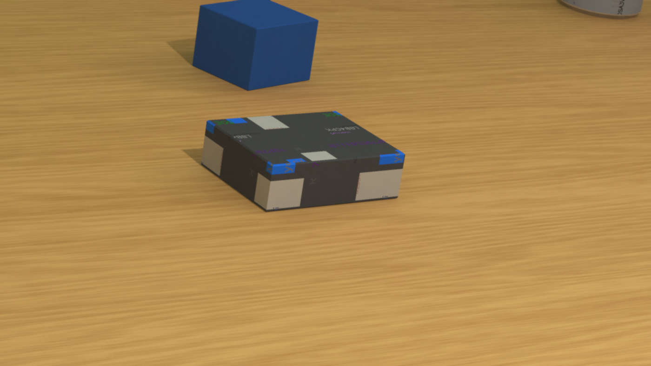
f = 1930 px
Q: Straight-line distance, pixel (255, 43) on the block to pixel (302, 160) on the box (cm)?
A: About 19 cm.
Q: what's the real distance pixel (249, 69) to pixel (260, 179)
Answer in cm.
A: About 19 cm.
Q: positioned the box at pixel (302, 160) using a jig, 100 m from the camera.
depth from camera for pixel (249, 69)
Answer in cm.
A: About 119 cm.
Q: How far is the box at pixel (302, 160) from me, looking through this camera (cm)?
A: Roughly 101 cm. The 100 m figure must have the wrong number or unit.
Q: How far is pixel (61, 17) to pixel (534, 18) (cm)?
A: About 38 cm.
